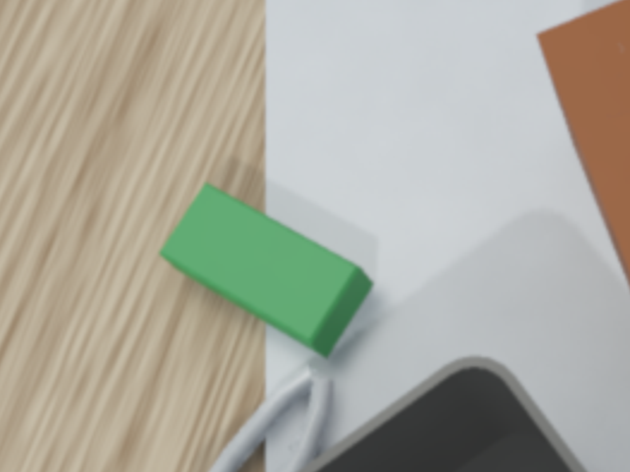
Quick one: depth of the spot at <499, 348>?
It's 40.3 centimeters away.
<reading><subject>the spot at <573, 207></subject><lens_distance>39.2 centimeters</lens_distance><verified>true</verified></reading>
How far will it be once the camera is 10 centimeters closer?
Going by the figure you gave, it's 29.2 centimeters.
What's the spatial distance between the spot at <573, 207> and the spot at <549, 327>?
Straight line: 3.4 centimeters.
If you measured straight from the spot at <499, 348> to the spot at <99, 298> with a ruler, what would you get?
I get 12.3 centimeters.
